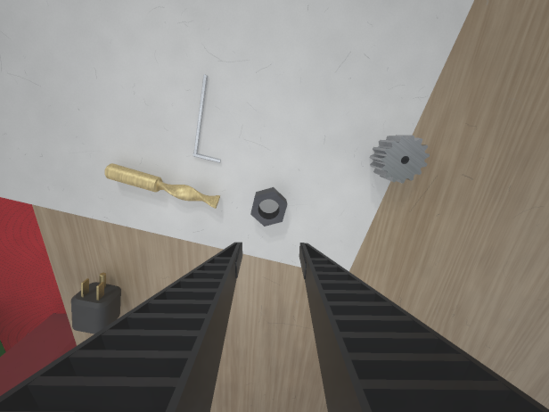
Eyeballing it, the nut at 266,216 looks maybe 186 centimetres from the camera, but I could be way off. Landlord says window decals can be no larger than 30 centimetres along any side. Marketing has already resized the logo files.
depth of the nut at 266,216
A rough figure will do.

~17 centimetres

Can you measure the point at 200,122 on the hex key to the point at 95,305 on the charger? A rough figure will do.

~17 centimetres

